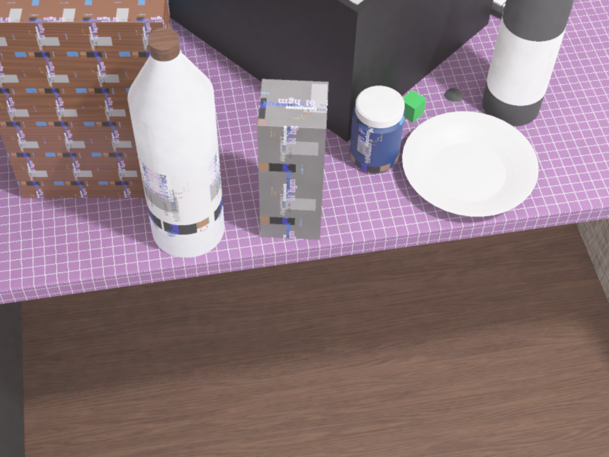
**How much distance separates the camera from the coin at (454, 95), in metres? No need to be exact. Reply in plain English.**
I'd say 1.34 meters.

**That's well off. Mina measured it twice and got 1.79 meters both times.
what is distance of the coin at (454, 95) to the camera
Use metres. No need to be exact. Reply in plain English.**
The camera is 1.79 meters from the coin at (454, 95).

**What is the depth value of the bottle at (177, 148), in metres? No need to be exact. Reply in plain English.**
1.37 meters from the camera.

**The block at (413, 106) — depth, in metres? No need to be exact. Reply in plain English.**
That's 1.73 meters.

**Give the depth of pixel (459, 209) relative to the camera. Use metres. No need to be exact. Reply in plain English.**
That's 1.62 meters.

